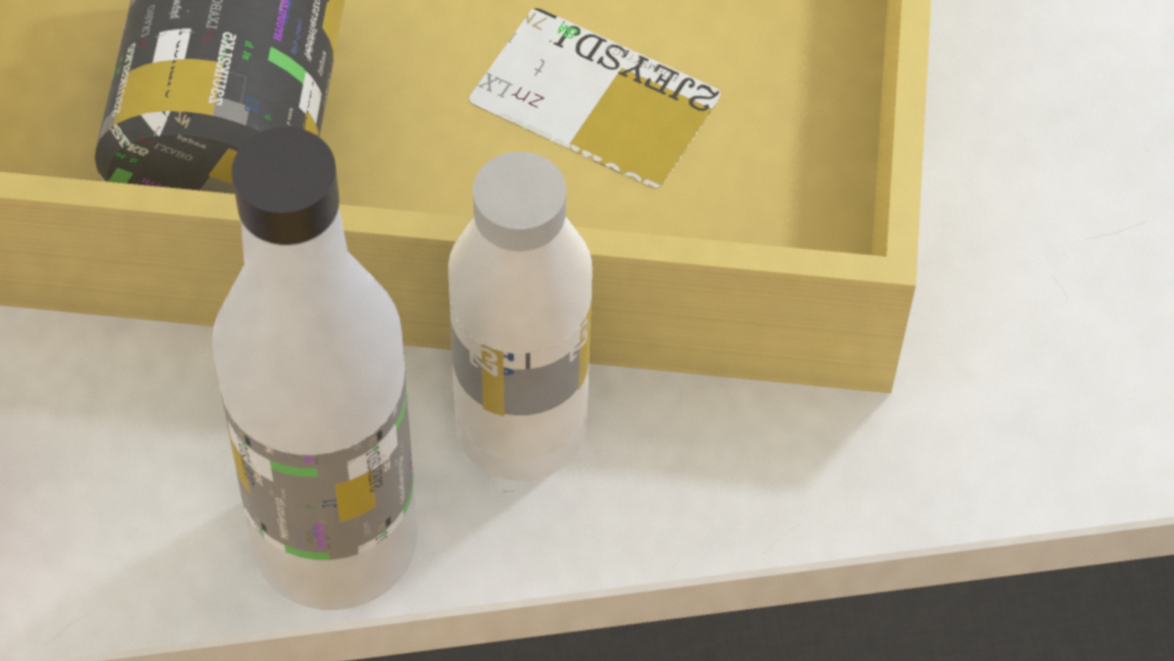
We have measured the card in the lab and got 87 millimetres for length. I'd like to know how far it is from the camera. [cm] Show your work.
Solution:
Real size = 8.7 cm (from the question)
Edge pixels: (501, 53), (690, 141)
Apparent size = √((690 − 501)² + (141 − 53)²) = 208 px
Focal length ≈ 2720 px
Depth = focal length × real size ÷ apparent size = 2720 × 8.7 ÷ 208 = 113.8 cm
